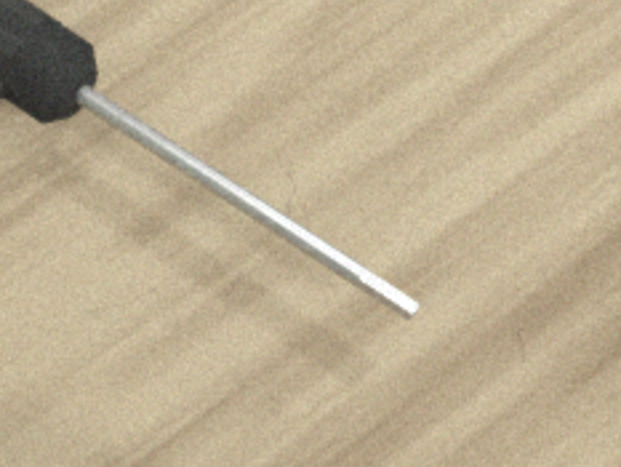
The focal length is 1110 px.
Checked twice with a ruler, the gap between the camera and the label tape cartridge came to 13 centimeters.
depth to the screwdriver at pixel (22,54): 17.5 centimeters
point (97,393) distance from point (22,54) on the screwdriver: 5.5 centimeters
